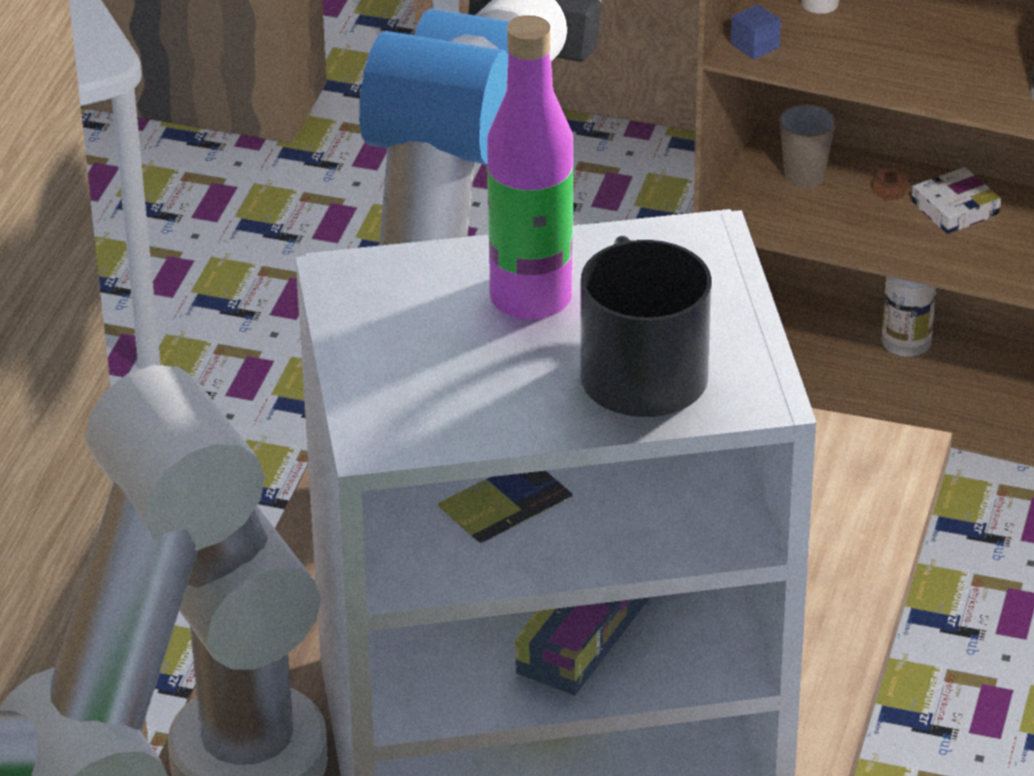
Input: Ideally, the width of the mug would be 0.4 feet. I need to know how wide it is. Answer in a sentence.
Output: Edge to edge, the mug spans 0.3 feet.
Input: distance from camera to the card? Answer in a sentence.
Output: The camera is separated from the card by 8.6 feet.
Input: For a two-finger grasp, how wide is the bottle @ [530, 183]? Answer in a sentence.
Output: For the bottle @ [530, 183], the width is 0.2 feet.
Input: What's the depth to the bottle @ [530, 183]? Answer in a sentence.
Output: The bottle @ [530, 183] sits 8.2 feet from the camera.
